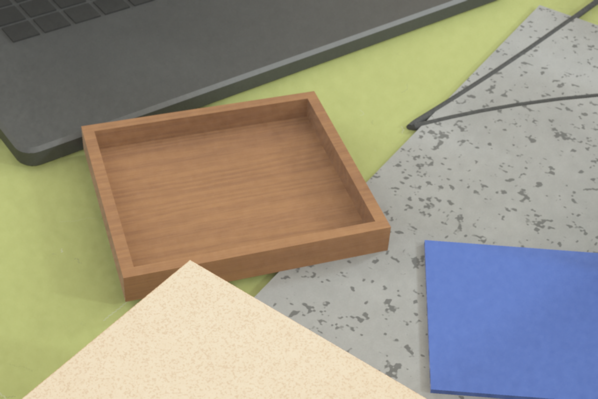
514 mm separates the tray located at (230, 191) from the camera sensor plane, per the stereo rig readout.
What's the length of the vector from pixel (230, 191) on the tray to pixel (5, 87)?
About 141 mm.
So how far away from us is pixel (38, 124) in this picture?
About 537 mm.
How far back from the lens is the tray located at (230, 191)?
514 mm.
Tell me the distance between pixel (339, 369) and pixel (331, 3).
About 332 mm.
